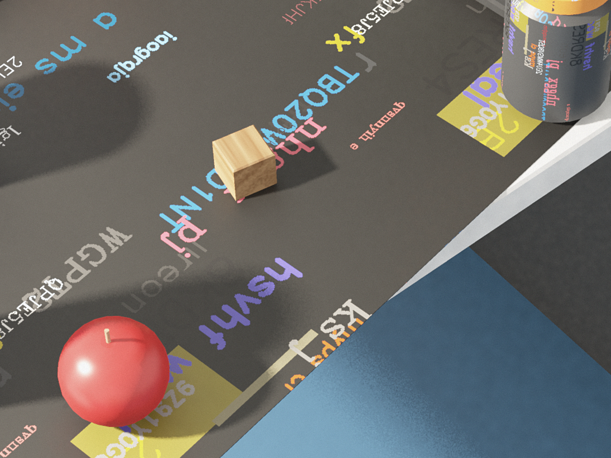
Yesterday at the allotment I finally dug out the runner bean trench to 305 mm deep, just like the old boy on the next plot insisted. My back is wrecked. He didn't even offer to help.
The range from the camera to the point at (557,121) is 1282 mm.
